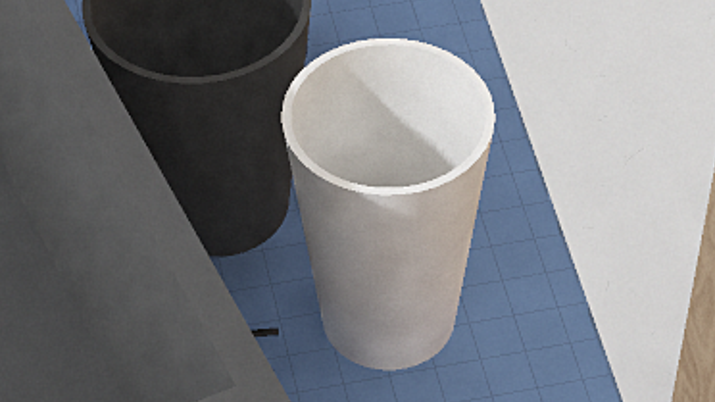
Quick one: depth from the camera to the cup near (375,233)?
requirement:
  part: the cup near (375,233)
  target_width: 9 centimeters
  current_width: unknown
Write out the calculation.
Physical span ≈ 6.1 cm
Edge pixels: (298, 203), (477, 203)
Span in pixels = 477 - 298 = 179 px
Focal length ≈ 2110 px
Depth = focal length × physical span / span in pixels = 2110 × 6.1 / 179 = 71.9 cm
